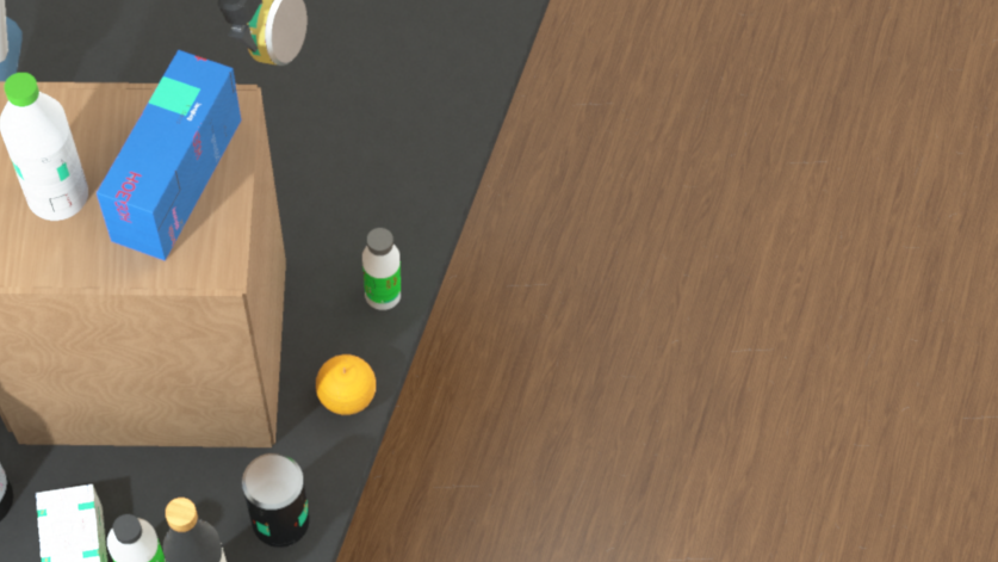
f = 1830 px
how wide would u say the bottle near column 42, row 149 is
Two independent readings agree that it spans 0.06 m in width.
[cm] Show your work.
Real size = 6.0 cm (given)
So the width is 6.0 cm.
